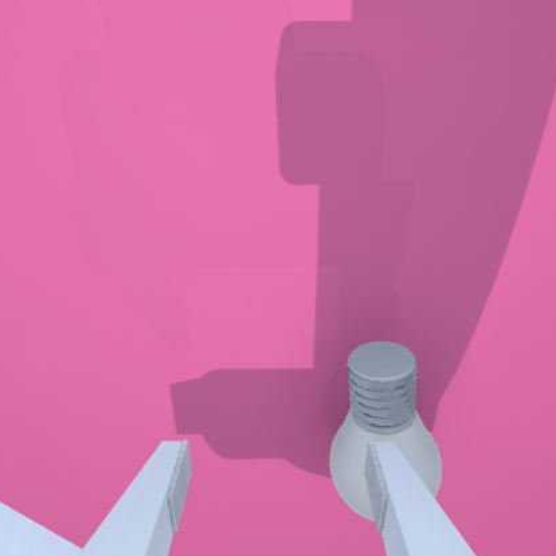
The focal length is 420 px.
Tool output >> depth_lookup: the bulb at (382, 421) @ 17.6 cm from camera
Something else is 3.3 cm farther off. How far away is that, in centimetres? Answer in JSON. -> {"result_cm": 20.9}
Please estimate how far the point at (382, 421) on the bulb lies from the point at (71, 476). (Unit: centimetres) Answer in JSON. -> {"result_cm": 18.6}
